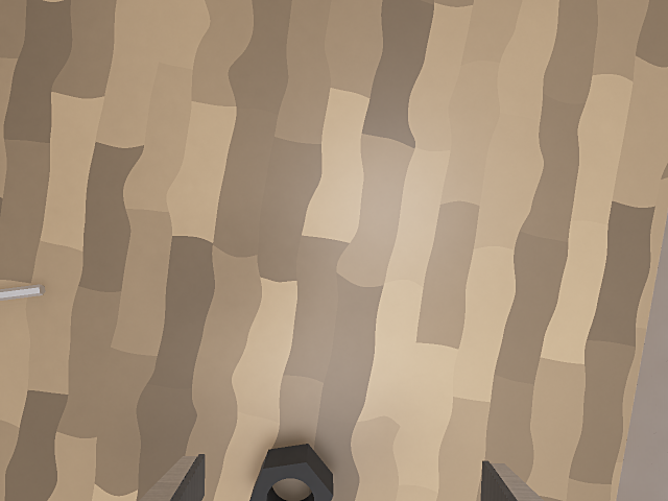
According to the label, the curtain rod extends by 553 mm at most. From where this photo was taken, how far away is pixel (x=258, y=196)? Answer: approximately 238 mm
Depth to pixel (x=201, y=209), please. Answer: approximately 238 mm
